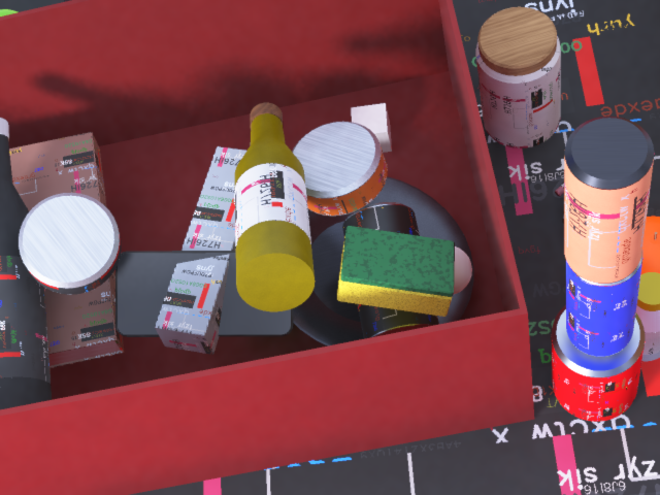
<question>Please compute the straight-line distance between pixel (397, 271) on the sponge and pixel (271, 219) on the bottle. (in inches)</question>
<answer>4.2 inches</answer>
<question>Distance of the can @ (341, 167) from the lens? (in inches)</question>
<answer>38.8 inches</answer>
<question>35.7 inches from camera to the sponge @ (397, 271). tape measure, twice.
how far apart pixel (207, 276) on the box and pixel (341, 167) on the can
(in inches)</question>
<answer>6 inches</answer>
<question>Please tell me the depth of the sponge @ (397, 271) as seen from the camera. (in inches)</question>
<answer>35.7 inches</answer>
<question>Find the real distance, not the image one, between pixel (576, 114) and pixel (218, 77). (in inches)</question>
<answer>14.6 inches</answer>
